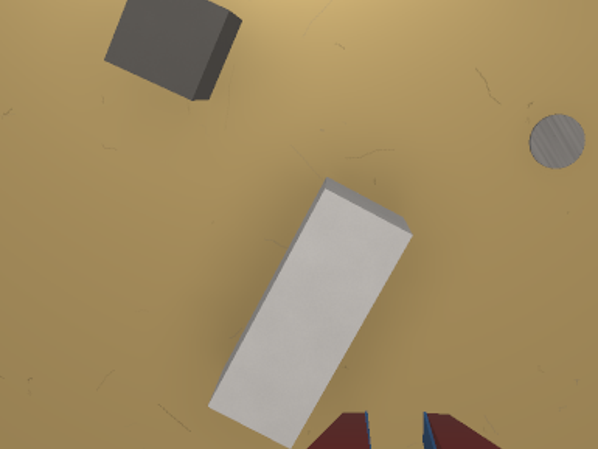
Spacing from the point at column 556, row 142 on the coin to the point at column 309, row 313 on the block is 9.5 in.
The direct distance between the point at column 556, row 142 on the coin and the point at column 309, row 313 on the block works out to 9.5 in.
